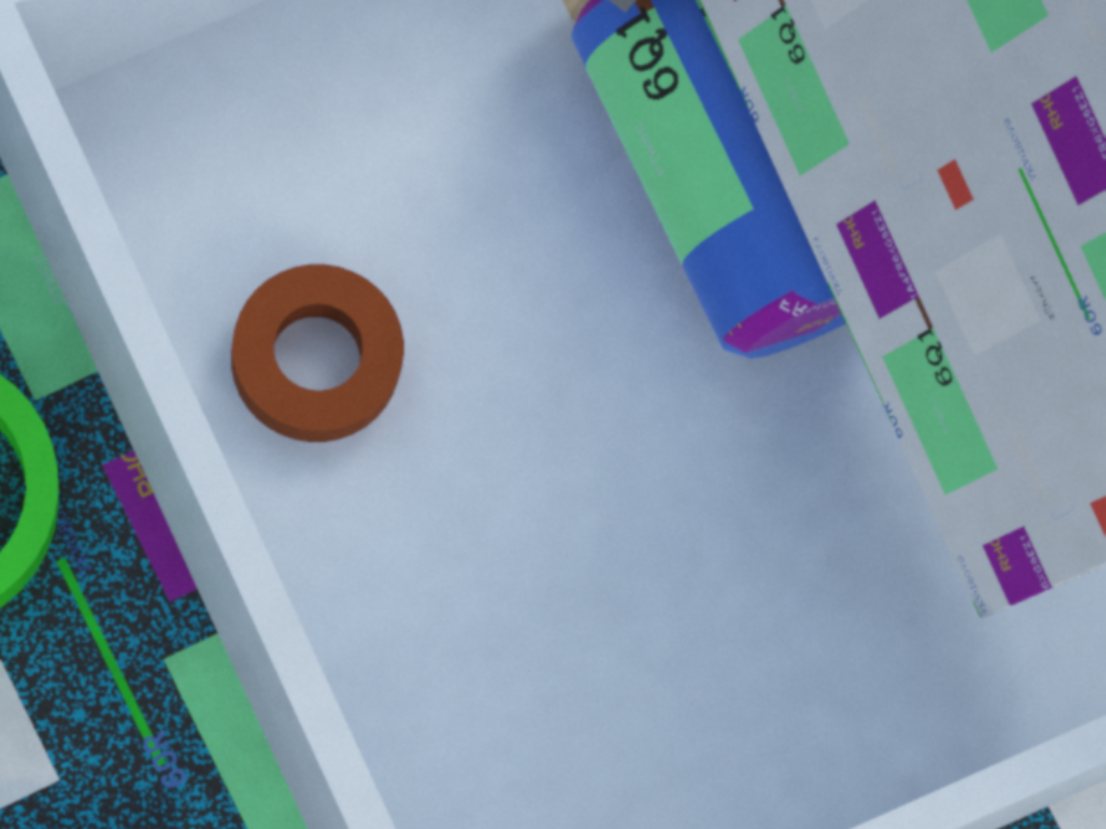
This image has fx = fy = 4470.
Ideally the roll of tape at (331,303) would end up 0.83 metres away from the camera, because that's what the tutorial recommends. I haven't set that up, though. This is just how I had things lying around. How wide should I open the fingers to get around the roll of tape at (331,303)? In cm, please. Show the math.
Distance from the camera ~ 160.3 cm
Endpoints: (231, 353), (403, 353)
Apparent span = 403 - 231 = 172 px
True span = distance from the camera * apparent span / focal length = 160.3 * 172 / 4470 = 6.2 cm
